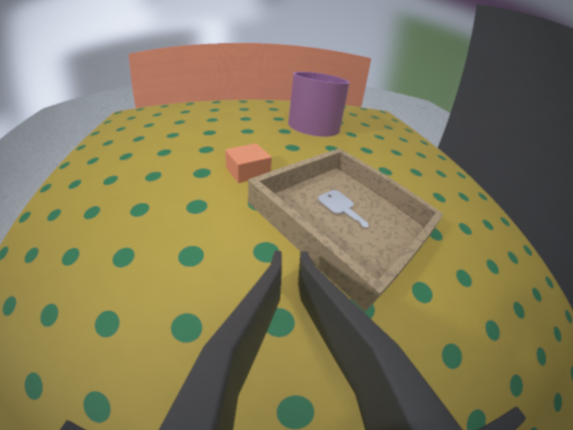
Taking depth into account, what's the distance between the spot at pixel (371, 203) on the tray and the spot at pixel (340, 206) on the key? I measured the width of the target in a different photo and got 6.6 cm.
Around 3.7 cm.
